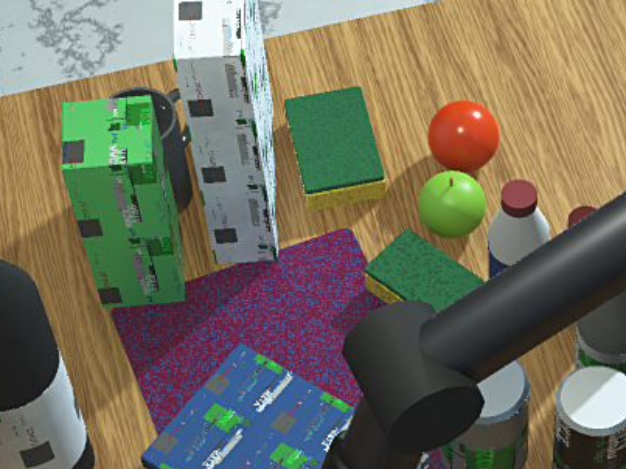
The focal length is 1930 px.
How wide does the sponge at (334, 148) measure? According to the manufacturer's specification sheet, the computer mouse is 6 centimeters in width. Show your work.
Distance from the camera ≈ 178.0 cm
Edges: (296, 157), (373, 139)
Size in the image = √((373 − 296)² + (157 − 139)²) = 79 px
Actual size = distance from the camera × size in the image ÷ focal length = 178.0 × 79 ÷ 1930 = 7.3 cm
